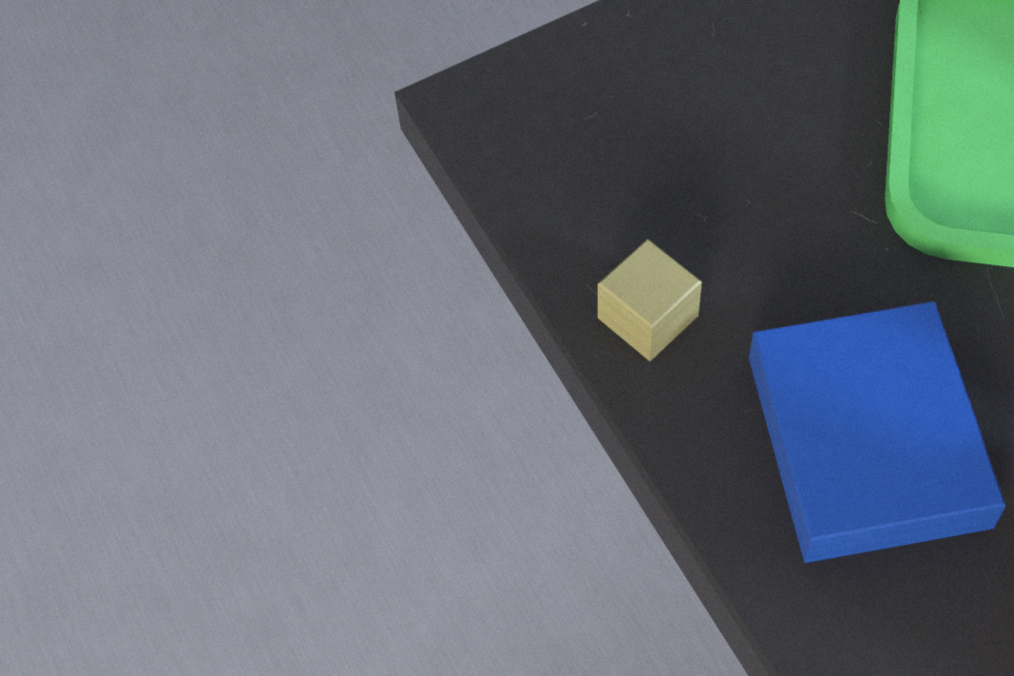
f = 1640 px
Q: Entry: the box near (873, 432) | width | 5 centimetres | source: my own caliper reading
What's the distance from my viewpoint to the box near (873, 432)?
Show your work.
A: Actual size ≈ 5.0 cm, as given
Opposite edges: (775, 456), (969, 404)
Size in the image = √((969 − 775)² + (456 − 404)²) = 201 px
Distance from the camera = focal length × actual size / size in the image = 1640 × 5.0 / 201 = 40.8 cm
